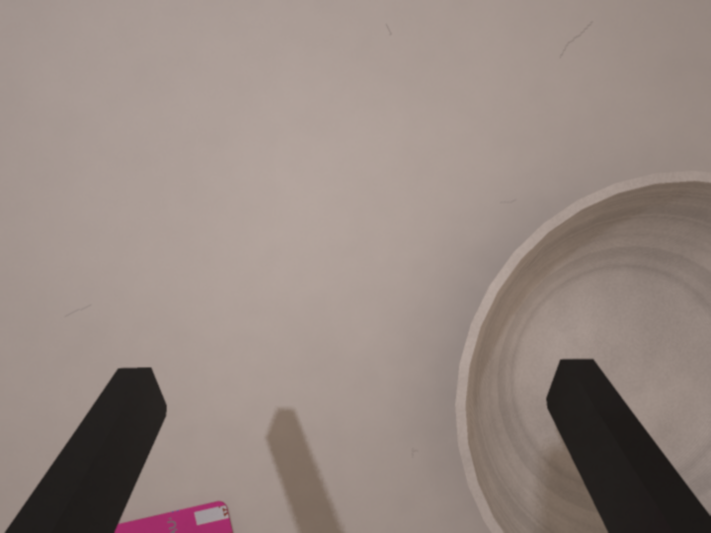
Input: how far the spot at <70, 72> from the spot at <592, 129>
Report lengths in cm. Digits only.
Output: 19.8
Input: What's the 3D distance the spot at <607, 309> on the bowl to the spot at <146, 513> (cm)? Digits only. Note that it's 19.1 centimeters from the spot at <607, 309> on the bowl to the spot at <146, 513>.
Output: 19.1
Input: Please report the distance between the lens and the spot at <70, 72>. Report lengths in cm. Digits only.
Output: 15
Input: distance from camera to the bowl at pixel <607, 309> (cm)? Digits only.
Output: 15.2
